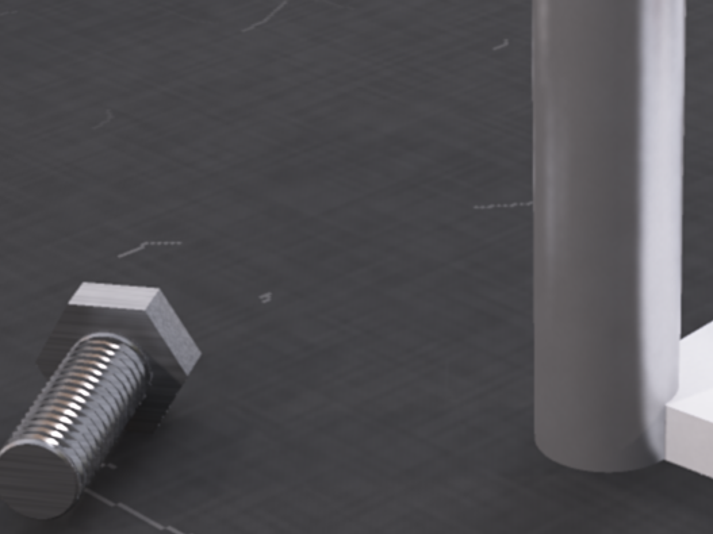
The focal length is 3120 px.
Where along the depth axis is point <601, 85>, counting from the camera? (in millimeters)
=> 386 mm
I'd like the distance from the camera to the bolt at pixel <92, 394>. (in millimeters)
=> 404 mm
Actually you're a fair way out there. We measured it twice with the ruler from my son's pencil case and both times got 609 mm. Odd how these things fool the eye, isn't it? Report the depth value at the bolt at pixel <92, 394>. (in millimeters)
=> 609 mm
